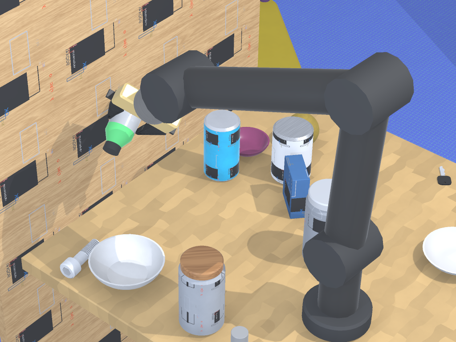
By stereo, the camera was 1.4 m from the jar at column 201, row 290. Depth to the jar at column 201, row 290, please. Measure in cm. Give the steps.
Depth = 140.0 cm, as given
Answer: 140.0 cm
